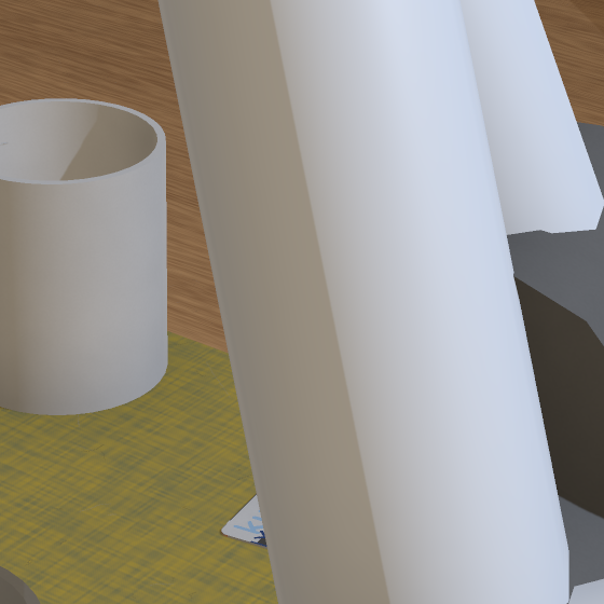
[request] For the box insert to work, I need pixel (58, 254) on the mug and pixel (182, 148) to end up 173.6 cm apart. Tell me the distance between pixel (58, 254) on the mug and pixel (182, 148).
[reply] 213.2 cm
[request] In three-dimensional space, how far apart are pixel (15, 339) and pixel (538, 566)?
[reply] 37.3 cm
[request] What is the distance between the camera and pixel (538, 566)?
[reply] 45.8 cm
